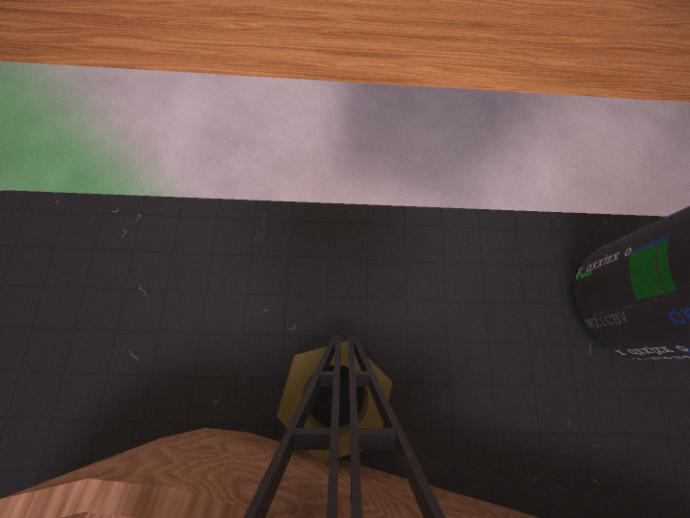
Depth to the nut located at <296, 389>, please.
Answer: ~13.7 centimetres
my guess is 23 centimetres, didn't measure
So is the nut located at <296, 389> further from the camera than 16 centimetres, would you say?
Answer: Nope
